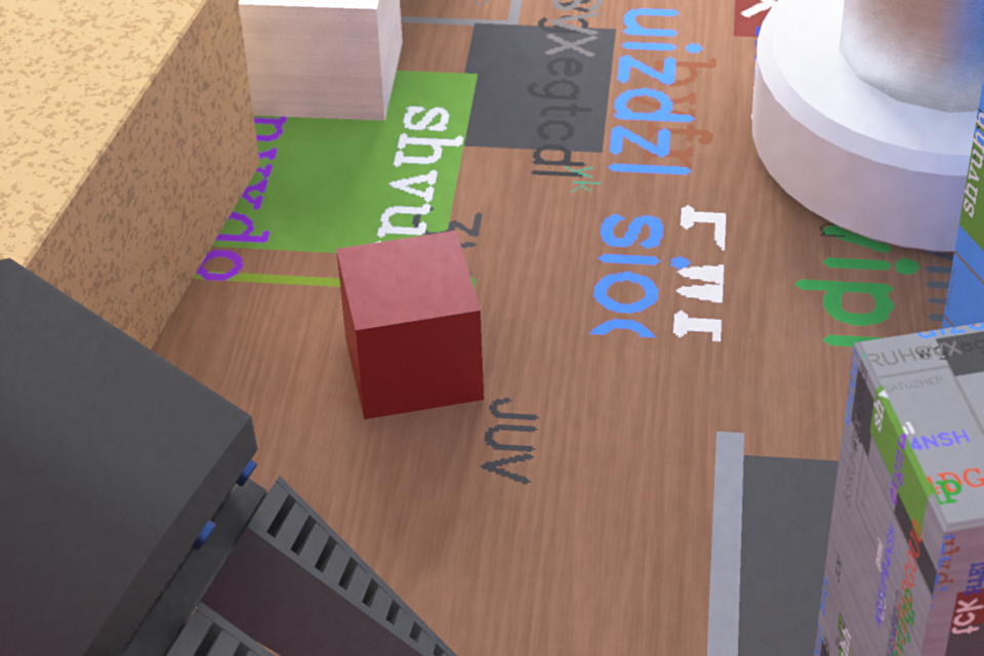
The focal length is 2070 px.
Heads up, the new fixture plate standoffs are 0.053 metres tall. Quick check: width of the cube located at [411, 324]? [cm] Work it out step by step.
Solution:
Depth ~ 53.1 cm
Edges: (346, 334), (479, 314)
Size in the image = sqrt((479 - 346)**2 + (334 - 314)**2) = 134 px
Physical size = depth * size in the image / focal length = 53.1 * 134 / 2070 = 3.4 cm
